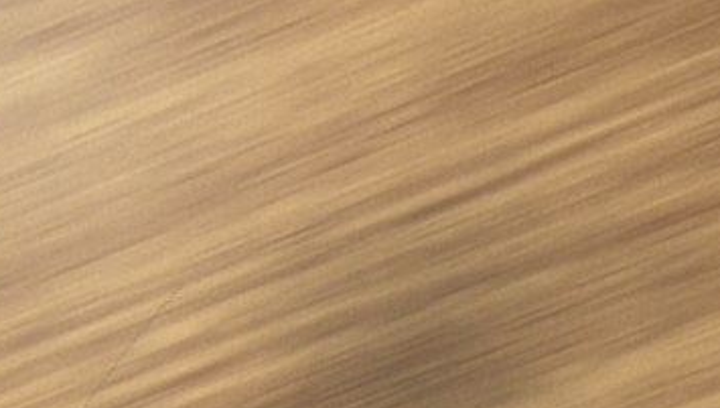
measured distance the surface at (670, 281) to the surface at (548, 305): 3.2 centimetres.
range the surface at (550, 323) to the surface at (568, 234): 2.3 centimetres.
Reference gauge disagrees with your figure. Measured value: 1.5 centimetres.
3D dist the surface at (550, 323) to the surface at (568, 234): 1.5 centimetres.
